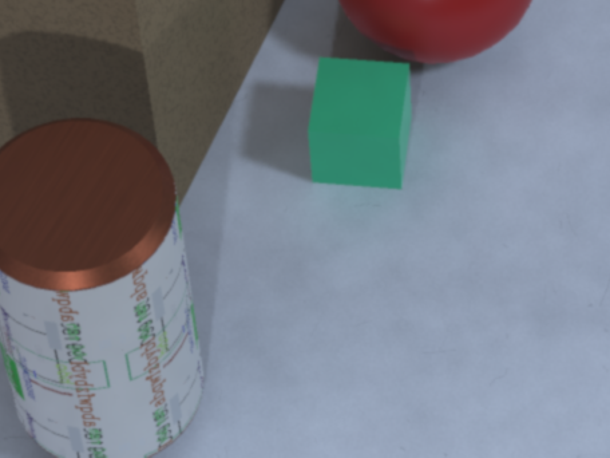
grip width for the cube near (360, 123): 0.037m
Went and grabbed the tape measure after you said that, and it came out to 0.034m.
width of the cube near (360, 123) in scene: 0.034m
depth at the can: 0.934m
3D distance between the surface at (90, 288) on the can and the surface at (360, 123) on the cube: 0.155m
